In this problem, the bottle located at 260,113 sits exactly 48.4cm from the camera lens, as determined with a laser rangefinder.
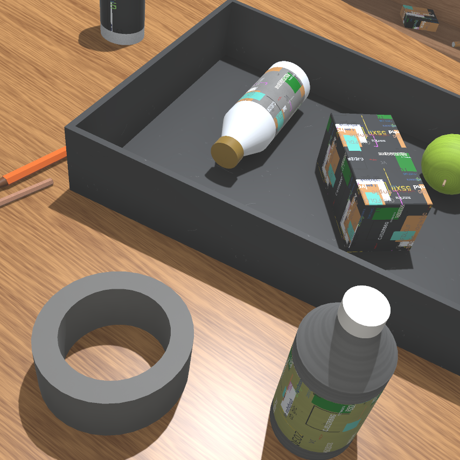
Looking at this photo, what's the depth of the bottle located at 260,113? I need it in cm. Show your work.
Depth = 48.4 cm (from the question)
So the depth is 48.4 cm.
